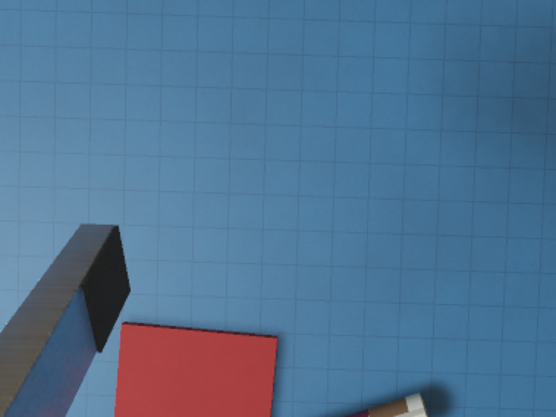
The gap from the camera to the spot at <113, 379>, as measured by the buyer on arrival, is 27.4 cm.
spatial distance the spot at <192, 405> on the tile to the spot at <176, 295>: 4.3 cm
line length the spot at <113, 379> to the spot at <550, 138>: 19.5 cm
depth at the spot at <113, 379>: 27.4 cm
